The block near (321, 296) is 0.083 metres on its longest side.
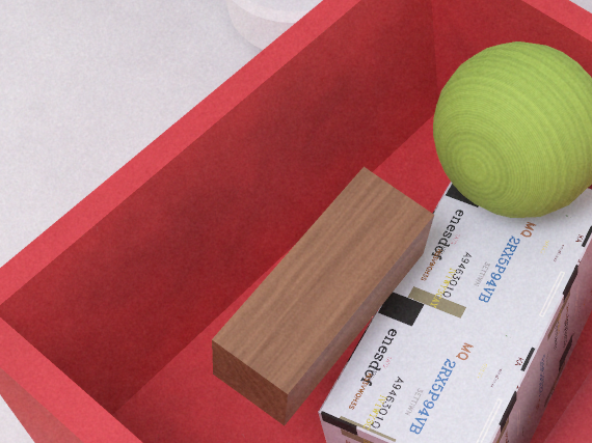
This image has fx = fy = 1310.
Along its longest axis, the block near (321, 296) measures 0.083 metres.
